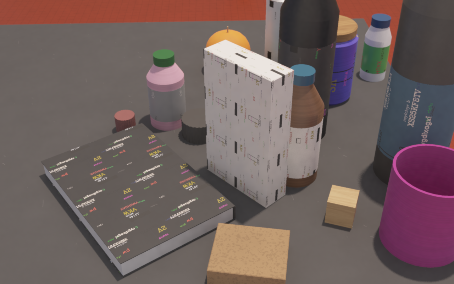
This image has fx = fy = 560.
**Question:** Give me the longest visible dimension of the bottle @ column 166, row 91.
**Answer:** Roughly 11.9 centimeters

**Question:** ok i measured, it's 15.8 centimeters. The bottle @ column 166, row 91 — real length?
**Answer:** 15.8 centimeters

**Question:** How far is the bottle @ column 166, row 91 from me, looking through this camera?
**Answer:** Roughly 105.6 centimeters

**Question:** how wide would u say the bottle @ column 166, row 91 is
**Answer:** Roughly 6.9 centimeters

